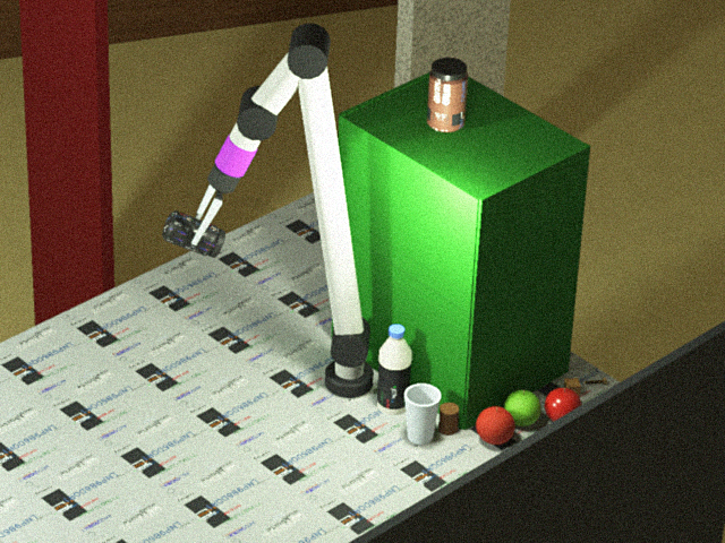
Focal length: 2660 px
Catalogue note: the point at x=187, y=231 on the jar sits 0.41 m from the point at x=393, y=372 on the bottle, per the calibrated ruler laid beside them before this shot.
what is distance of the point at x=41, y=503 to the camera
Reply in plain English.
The distance from the camera to the point at x=41, y=503 is 4.18 m.

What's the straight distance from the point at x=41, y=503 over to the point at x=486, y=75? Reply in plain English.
The distance from the point at x=41, y=503 to the point at x=486, y=75 is 2.17 m.

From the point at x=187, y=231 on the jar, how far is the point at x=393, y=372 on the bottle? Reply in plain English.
Between the point at x=187, y=231 on the jar and the point at x=393, y=372 on the bottle, the distance is 0.41 m.

